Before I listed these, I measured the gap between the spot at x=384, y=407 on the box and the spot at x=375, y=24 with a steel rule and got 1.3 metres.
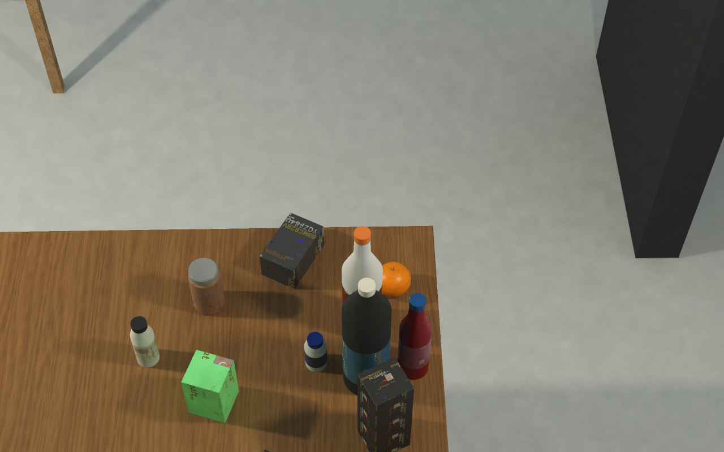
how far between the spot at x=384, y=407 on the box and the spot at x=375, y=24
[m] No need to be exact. 1.3 metres
